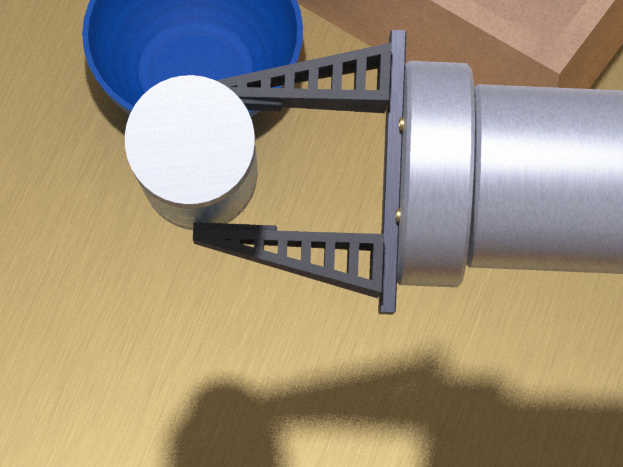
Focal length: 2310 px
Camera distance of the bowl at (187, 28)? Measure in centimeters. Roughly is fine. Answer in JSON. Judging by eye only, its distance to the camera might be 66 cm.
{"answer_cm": 125}
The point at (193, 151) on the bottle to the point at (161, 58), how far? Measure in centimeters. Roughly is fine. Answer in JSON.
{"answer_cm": 45}
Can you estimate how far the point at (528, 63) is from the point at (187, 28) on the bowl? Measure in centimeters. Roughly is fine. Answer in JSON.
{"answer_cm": 20}
